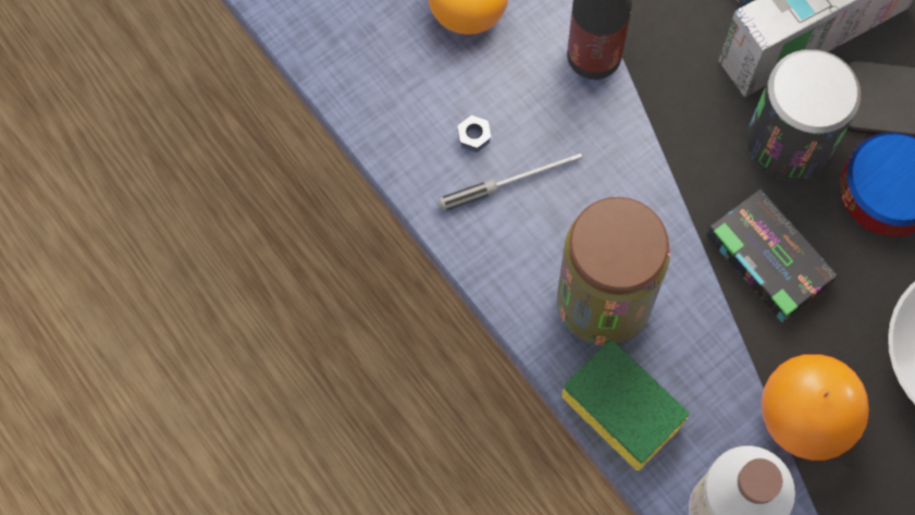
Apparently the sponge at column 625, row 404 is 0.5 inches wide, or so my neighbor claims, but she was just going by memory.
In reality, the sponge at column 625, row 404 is 3.4 inches wide.
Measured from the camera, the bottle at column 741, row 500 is 39.1 inches away.
